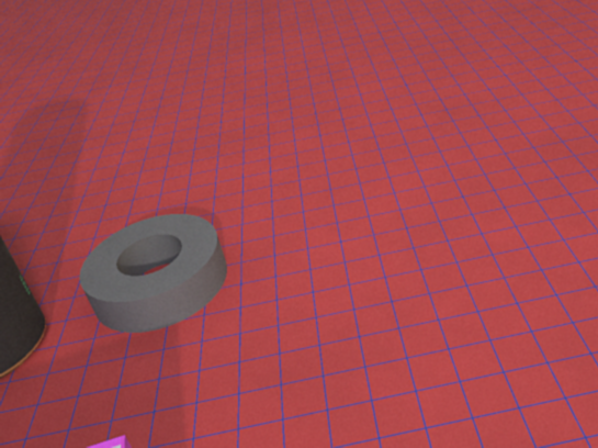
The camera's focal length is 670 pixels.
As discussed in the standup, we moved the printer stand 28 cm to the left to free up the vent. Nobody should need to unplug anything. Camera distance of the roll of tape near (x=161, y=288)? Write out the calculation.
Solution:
Actual size: about 6.3 cm
Edge pixels: (91, 303), (219, 242)
Apparent size = sqrt((219 - 91)^2 + (303 - 242)^2) = 142 px
Distance from the camera = focal length * actual size / apparent size = 670 * 6.3 / 142 = 29.7 cm
